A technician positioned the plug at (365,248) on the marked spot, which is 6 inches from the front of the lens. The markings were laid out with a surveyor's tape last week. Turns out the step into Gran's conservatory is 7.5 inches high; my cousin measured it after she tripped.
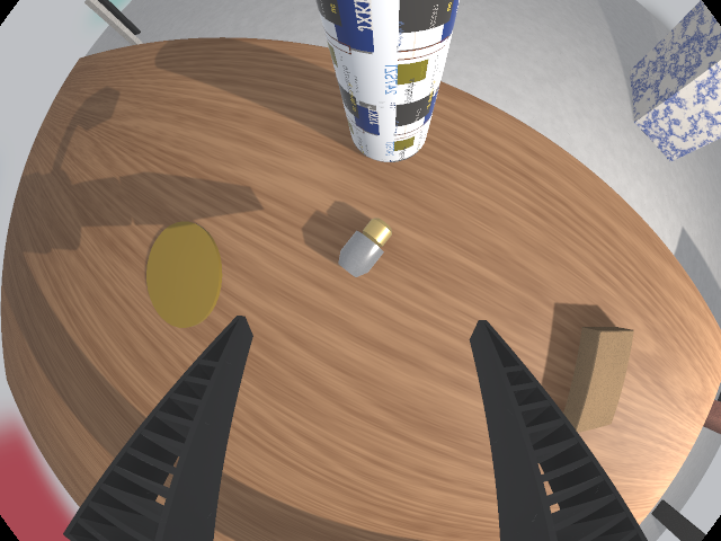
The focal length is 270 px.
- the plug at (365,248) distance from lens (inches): 6
